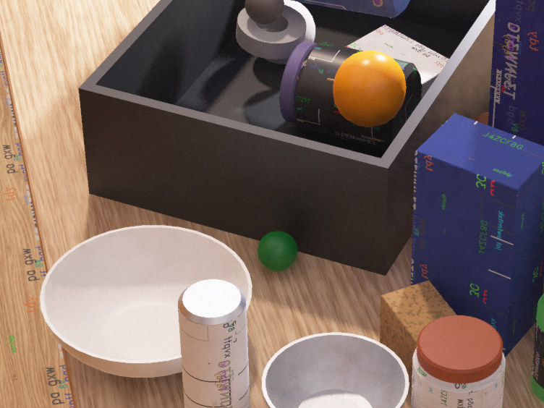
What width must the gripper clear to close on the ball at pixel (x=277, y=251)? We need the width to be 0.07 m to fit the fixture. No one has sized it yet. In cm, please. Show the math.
Depth ≈ 174.1 cm
Edges: (257, 251), (297, 251)
Size in the image = 297 - 257 = 40 px
Focal length ≈ 1970 px
True size = depth · size in the image / focal length = 174.1 · 40 / 1970 = 3.5 cm
